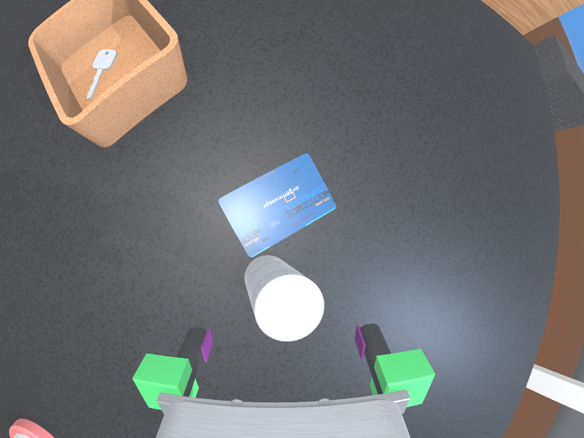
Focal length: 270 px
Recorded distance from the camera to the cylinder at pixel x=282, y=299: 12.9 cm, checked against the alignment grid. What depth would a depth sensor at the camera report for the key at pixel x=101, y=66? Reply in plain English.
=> The camera is 17 cm from the key at pixel x=101, y=66.
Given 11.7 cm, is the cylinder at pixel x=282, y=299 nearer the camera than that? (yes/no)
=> No.
